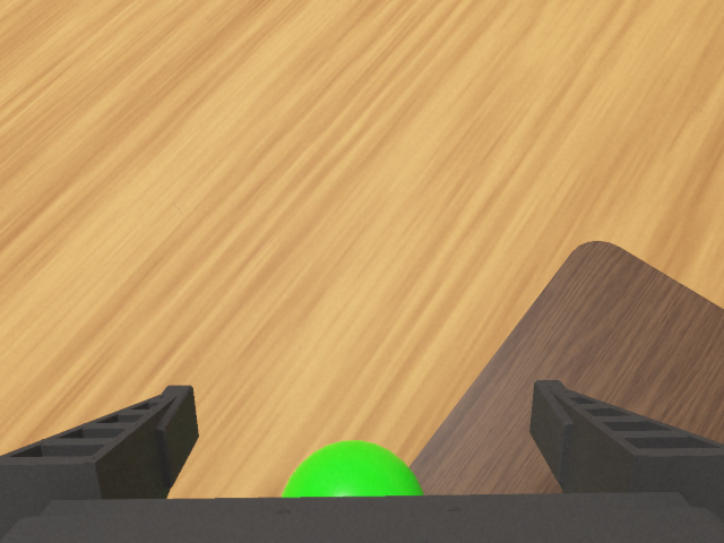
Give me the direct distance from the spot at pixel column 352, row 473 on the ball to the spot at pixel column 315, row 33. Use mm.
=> 285
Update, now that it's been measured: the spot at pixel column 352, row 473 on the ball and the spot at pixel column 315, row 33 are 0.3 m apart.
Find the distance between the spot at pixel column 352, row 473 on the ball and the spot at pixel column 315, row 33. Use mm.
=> 300
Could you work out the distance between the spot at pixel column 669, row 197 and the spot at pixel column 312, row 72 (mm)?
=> 235
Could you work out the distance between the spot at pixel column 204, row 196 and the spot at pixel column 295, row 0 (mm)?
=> 177
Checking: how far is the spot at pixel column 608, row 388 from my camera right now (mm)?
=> 235
